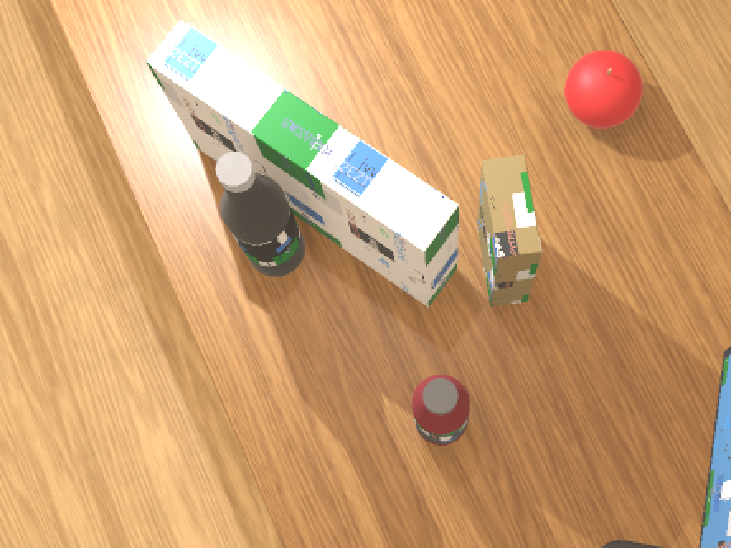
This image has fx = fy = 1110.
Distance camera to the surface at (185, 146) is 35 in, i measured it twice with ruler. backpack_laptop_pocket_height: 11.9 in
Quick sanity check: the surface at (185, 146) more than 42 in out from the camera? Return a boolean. false
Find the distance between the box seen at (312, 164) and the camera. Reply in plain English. 28.2 in.
